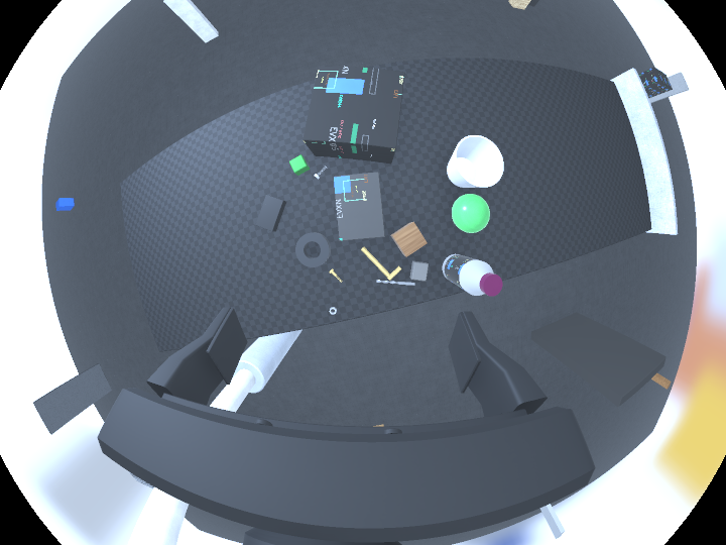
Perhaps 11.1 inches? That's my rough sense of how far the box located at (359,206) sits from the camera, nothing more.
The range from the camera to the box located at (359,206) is 14.1 inches.
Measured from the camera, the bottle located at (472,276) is 13.2 inches away.
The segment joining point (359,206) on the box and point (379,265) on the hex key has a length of 5.4 inches.
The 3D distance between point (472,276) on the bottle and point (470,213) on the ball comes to 4.5 inches.
